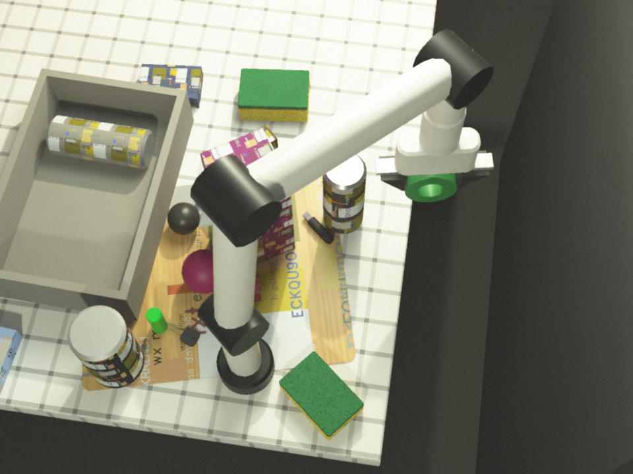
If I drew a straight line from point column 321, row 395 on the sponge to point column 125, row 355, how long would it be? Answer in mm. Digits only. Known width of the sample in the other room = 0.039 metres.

234

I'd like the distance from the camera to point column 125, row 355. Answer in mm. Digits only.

1061

